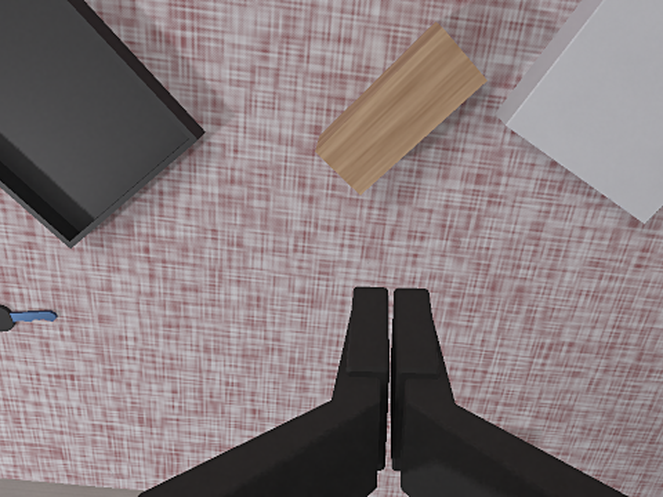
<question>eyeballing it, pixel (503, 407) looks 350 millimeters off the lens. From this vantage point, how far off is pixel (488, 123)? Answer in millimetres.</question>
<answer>That's 311 mm.</answer>
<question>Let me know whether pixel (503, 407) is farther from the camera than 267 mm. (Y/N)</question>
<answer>Y</answer>
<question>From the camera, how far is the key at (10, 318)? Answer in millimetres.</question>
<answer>It's roughly 385 mm from the lens.</answer>
